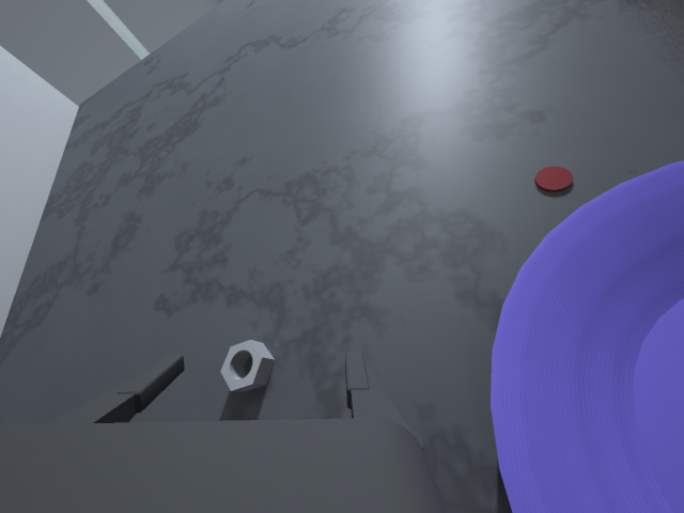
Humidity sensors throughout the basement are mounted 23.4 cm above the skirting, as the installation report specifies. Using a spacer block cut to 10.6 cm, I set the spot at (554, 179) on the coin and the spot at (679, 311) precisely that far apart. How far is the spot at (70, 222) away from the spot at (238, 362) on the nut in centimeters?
47.2 cm.
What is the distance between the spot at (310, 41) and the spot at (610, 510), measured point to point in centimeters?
59.9 cm.
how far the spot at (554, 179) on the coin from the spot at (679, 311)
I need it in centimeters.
10.6 cm.
